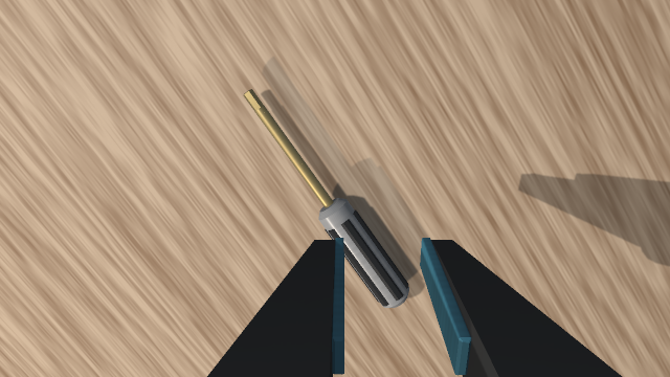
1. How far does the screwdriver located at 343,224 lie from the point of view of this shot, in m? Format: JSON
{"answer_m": 0.211}
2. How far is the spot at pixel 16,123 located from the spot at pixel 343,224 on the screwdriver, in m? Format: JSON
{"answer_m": 0.187}
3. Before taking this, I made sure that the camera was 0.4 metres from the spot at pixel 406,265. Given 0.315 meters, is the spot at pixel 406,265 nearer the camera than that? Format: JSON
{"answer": false}
